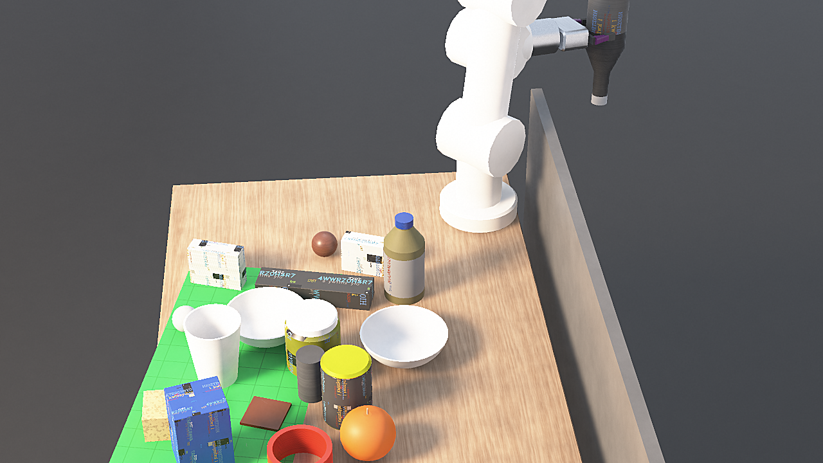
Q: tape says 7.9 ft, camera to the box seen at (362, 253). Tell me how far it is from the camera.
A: 7.9 ft
